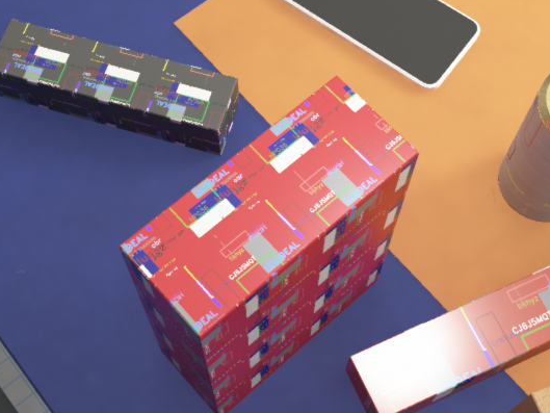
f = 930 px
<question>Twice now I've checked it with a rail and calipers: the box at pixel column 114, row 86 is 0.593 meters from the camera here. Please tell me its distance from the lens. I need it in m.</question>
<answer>0.593</answer>
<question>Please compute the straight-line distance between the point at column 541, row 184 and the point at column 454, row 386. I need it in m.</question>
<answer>0.13</answer>
